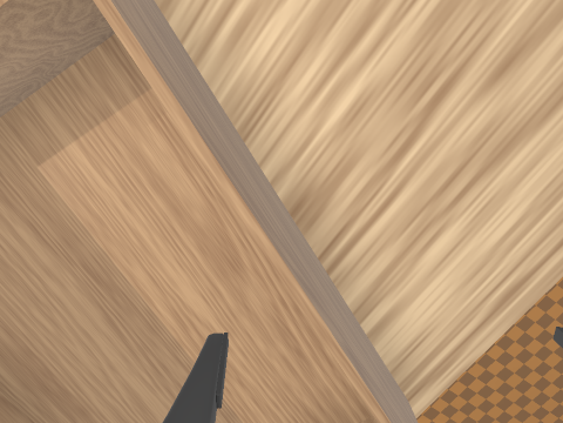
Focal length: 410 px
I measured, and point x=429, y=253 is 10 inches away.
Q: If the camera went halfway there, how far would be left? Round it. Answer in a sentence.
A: It works out to 5 inches.
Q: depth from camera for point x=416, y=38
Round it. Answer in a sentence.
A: It's 8 inches away.
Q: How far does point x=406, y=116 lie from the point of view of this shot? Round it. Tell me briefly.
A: 9 inches from the camera.
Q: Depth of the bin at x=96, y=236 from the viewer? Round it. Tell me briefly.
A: Depth: 9 inches.
